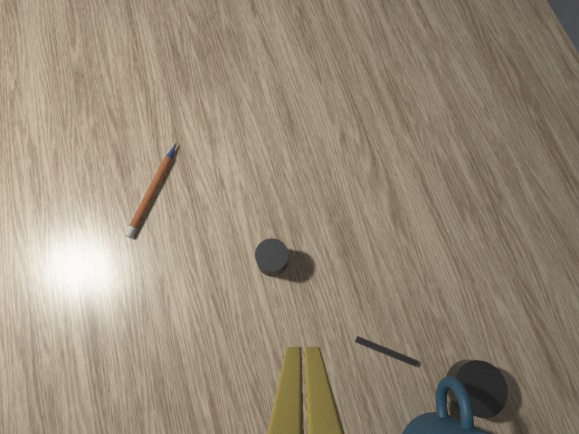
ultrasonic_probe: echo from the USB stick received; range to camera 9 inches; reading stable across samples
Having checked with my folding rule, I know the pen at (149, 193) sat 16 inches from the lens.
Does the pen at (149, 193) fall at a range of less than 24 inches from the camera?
yes
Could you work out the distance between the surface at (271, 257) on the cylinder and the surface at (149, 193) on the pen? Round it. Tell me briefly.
I get 6 inches.
